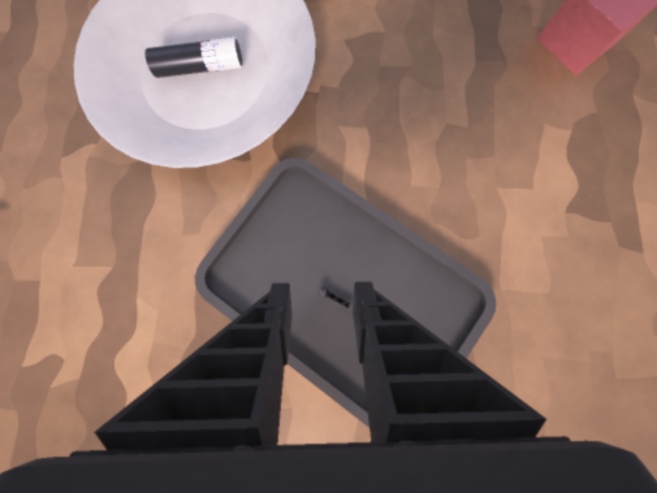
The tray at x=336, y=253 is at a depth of 236 millimeters.
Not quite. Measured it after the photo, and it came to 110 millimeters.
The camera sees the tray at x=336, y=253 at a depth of 110 millimeters.
